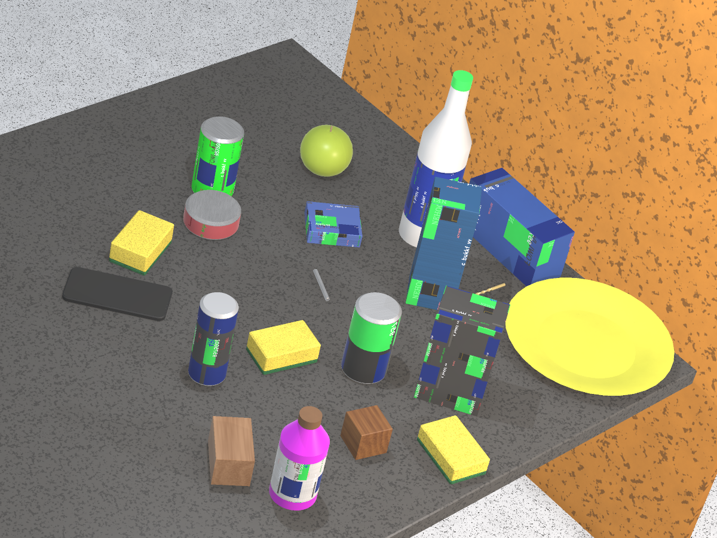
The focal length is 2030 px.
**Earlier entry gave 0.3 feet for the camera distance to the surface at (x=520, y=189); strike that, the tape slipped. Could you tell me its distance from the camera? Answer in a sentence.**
The surface at (x=520, y=189) has a depth from the camera of 10.3 feet.

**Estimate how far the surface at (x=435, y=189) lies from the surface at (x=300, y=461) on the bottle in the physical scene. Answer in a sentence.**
In the real scene, the surface at (x=300, y=461) on the bottle and the surface at (x=435, y=189) are separated by 1.7 feet, point to point.

